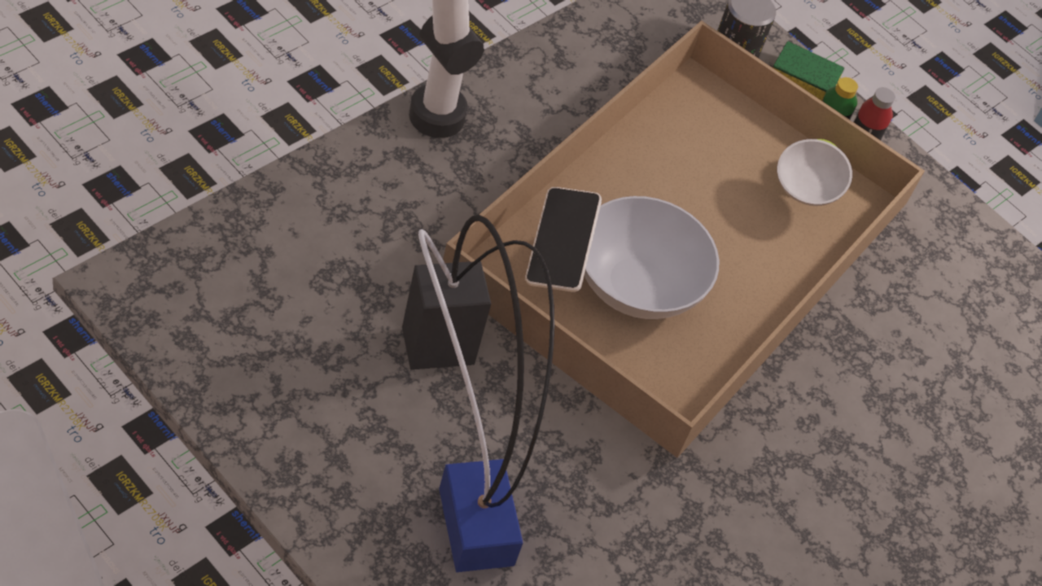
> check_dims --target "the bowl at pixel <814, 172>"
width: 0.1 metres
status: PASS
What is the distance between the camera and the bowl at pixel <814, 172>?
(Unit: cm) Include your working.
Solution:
Real span ≈ 10.0 cm (as stated)
Opposite edges: (777, 172), (851, 172)
Span in the image = 851 − 777 = 74 px
Focal length ≈ 1720 px
Distance = focal length × real span ÷ span in the image = 1720 × 10.0 ÷ 74 = 232.4 cm
